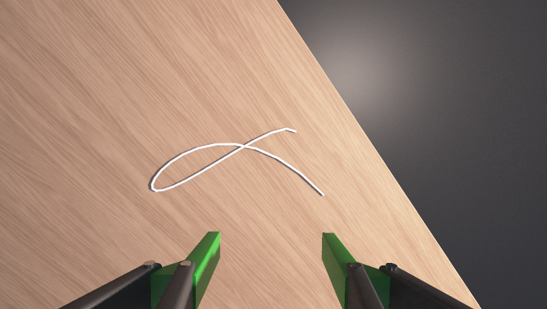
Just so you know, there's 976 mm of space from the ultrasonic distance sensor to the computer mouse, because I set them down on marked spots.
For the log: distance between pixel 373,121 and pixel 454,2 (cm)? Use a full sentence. The straight-line distance between pixel 373,121 and pixel 454,2 is 58.3 cm.
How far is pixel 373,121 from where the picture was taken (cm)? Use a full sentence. Relative to the camera, pixel 373,121 sits at a depth of 122 cm.
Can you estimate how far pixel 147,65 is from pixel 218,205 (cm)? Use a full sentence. The segment joining pixel 218,205 and pixel 147,65 has a length of 19.1 cm.
